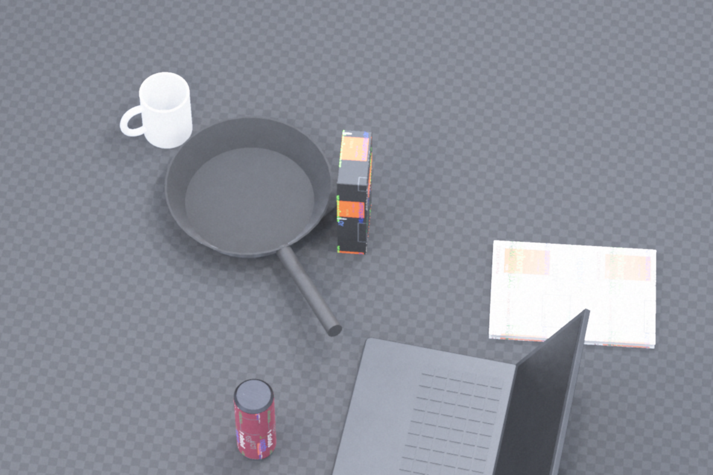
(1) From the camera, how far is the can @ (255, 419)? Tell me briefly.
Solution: 3.48 meters from the camera.
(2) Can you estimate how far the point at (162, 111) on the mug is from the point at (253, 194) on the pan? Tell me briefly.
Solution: 0.18 meters
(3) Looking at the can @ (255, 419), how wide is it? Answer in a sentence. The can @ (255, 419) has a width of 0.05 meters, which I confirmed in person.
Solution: The answer is 0.05 meters.
